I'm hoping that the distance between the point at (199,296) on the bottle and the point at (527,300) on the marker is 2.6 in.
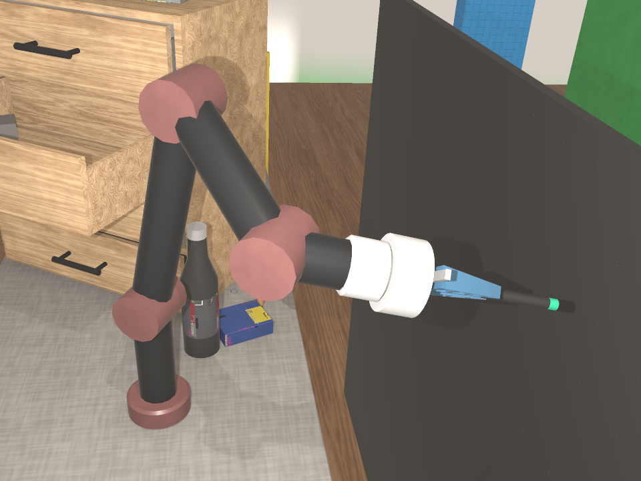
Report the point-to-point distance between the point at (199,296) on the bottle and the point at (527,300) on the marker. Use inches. About 20.3 in apart.
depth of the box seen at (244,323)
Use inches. 43.8 in from the camera.
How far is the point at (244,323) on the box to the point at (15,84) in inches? Roughly 23.4 in.
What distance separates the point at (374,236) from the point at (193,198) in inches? ~32.7 in
